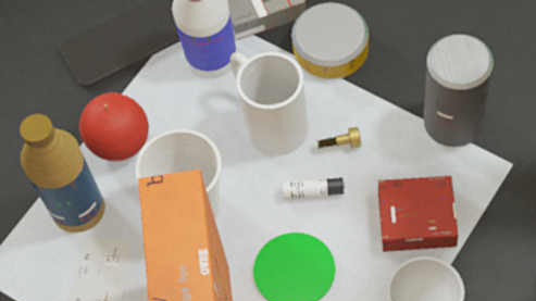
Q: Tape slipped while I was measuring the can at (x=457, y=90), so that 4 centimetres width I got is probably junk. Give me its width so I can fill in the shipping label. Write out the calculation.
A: Depth ≈ 117.1 cm
Endpoints: (425, 89), (488, 93)
Apparent size = √((488 − 425)² + (93 − 89)²) = 63 px
Focal length ≈ 1150 px
Physical size = depth × apparent size / focal length = 117.1 × 63 / 1150 = 6.4 cm
